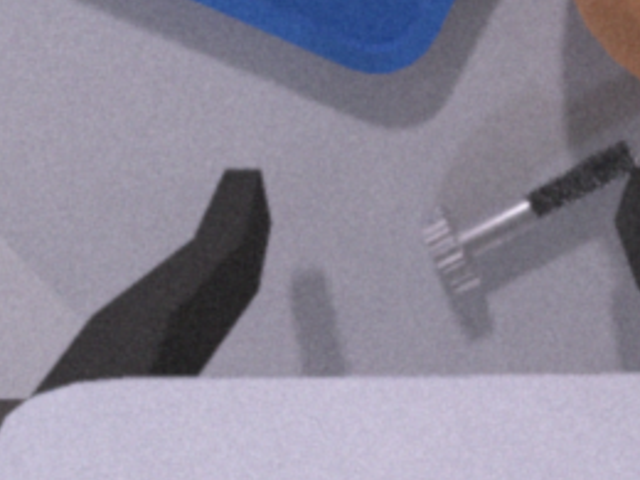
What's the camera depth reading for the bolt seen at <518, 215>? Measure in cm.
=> 12.8 cm.
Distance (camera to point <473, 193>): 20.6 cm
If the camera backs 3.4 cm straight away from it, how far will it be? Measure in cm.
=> 24 cm.
